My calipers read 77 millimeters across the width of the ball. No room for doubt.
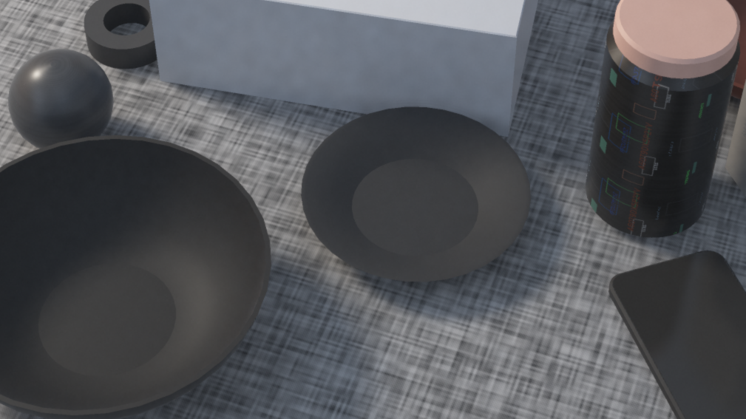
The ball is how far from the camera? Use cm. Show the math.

True size ~ 7.7 cm (as stated)
Opposite edges: (8, 106), (110, 85)
Apparent size = sqrt((110 - 8)**2 + (106 - 85)**2) = 104 px
Focal length ~ 1610 px
Distance from the camera = focal length * true size / apparent size = 1610 * 7.7 / 104 = 119.2 cm
